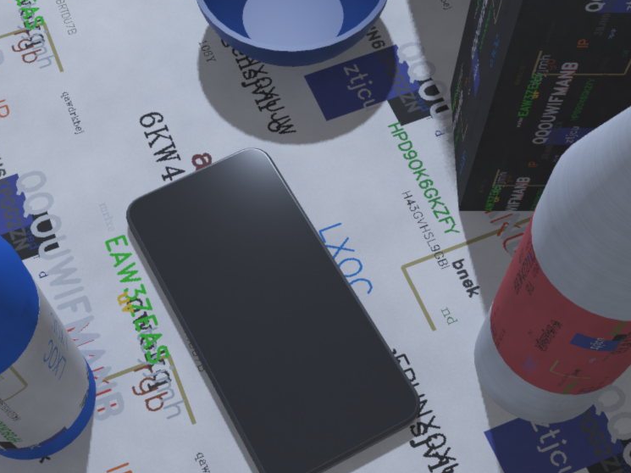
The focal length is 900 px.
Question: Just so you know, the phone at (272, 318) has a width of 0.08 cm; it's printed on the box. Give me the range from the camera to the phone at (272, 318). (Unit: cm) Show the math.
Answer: 0.08 cm can't be right, so I'll go by the picture.
Actual span ≈ 7.7 cm
Edge pixels: (195, 353), (343, 275)
Apparent span = √((343 - 195)² + (353 - 275)²) = 167 px
Depth = focal length × actual span / apparent span = 900 × 7.7 / 167 = 41.5 cm
